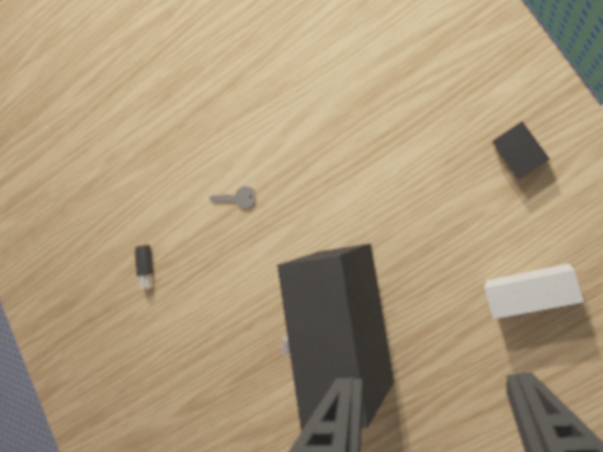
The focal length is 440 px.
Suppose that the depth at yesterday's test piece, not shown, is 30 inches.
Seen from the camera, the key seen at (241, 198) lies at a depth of 20 inches.
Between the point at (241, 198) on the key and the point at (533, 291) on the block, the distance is 12 inches.
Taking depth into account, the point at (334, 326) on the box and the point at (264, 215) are 7 inches apart.
